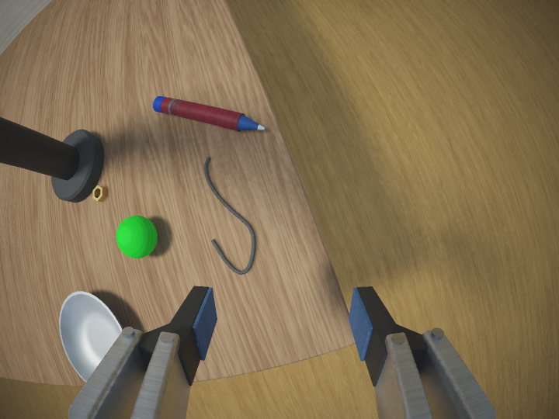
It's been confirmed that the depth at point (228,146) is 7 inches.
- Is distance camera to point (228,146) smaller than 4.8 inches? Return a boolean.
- false
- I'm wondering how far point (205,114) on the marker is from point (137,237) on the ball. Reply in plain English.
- Straight line: 3.6 inches.
